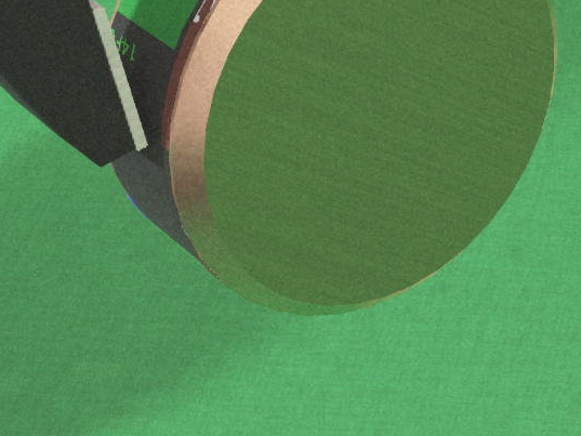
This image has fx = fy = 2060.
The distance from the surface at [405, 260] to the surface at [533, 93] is 1.6 in.
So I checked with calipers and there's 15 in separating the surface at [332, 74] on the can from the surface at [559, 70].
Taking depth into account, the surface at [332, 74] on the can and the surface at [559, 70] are 15 in apart.
